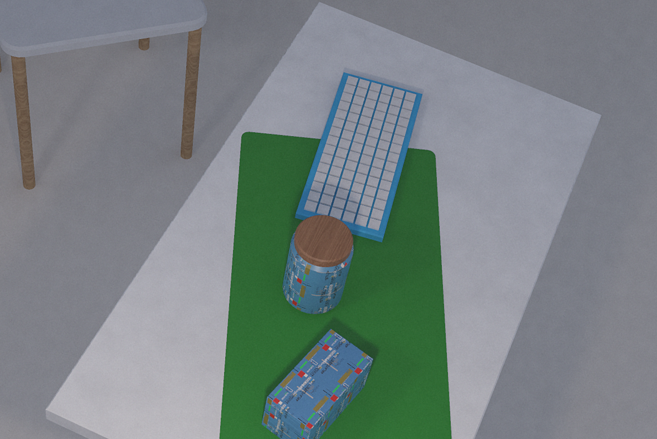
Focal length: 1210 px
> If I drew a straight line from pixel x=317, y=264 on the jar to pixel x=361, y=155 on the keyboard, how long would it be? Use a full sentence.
Measured point to point, pixel x=317, y=264 on the jar and pixel x=361, y=155 on the keyboard are 1 ft apart.
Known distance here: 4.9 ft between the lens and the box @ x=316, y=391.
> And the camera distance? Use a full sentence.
The camera is separated from the box @ x=316, y=391 by 4.9 ft.
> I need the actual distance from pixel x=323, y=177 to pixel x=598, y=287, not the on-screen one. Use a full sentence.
Between pixel x=323, y=177 and pixel x=598, y=287, the distance is 4.3 ft.
